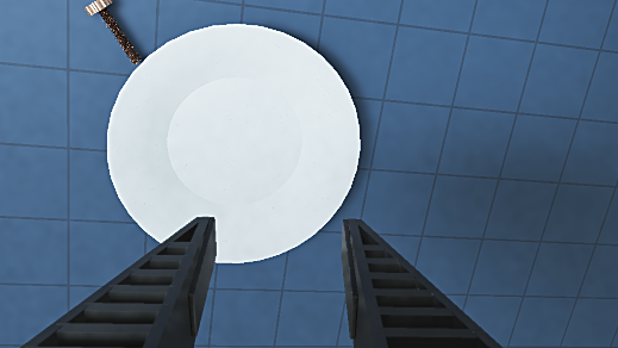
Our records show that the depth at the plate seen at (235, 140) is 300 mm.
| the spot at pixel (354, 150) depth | 300 mm. |
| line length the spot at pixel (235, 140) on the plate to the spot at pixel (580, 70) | 195 mm. |
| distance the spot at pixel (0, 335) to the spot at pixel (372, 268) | 289 mm. |
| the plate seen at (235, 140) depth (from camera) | 300 mm. |
